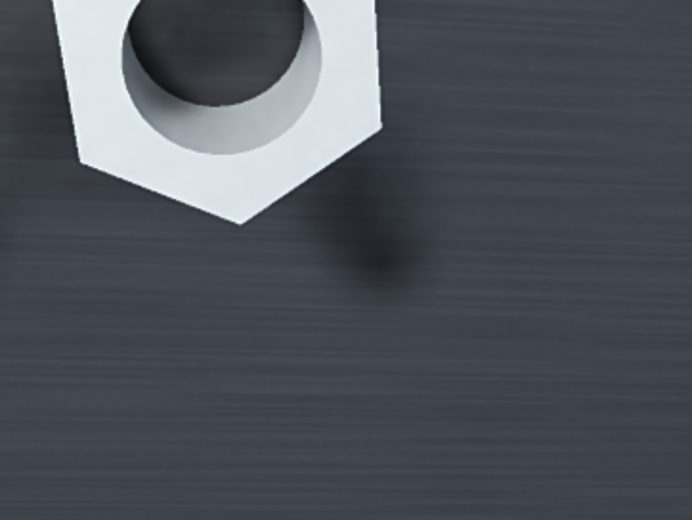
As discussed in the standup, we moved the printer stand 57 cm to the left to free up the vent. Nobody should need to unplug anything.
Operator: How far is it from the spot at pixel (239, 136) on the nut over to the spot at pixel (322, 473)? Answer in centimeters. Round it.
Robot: 5 cm
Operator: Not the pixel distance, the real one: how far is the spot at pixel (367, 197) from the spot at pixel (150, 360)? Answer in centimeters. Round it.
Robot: 3 cm
